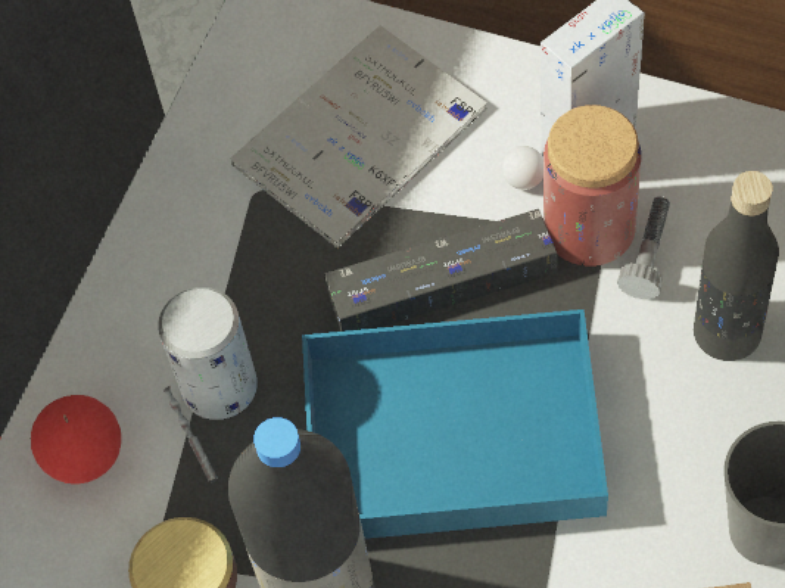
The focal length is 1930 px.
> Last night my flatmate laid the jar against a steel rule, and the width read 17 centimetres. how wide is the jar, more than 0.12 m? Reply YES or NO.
YES
